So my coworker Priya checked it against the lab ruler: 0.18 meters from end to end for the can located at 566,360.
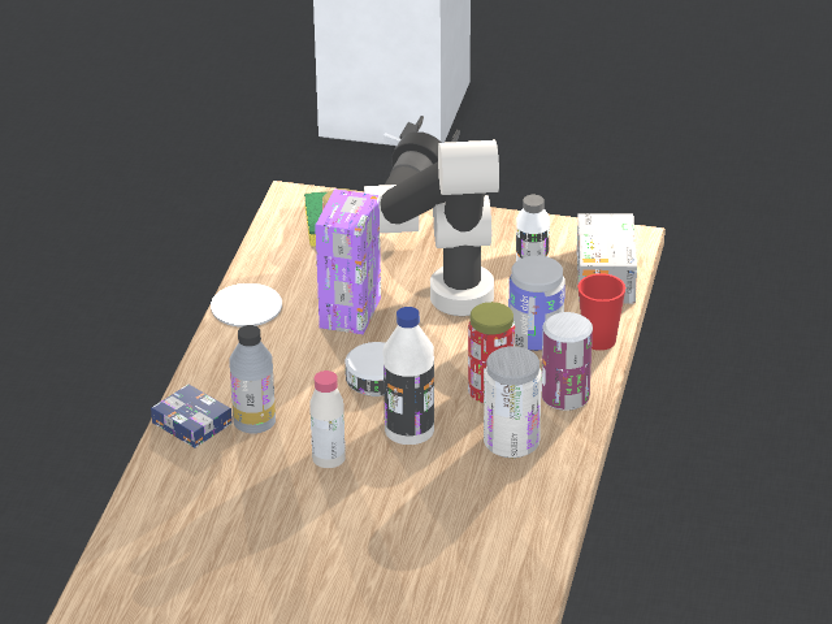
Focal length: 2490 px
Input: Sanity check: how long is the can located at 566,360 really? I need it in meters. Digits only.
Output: 0.18
